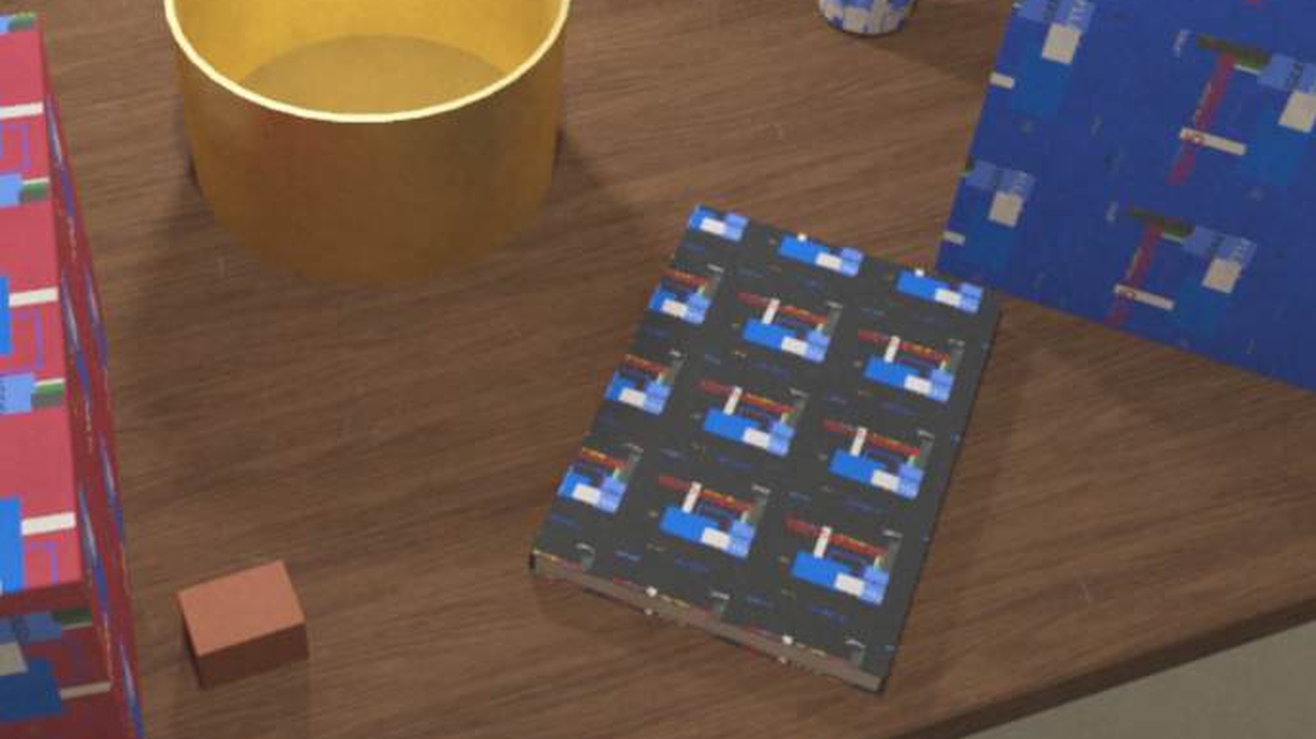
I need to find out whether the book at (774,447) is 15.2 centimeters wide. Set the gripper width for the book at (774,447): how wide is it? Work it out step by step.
Depth ~ 84.0 cm
Edges: (611, 386), (942, 496)
Span in the image = sqrt((942 - 611)**2 + (496 - 386)**2) = 349 px
Focal length ~ 1810 px
True span = depth * span in the image / focal length = 84.0 * 349 / 1810 = 16.2 cm
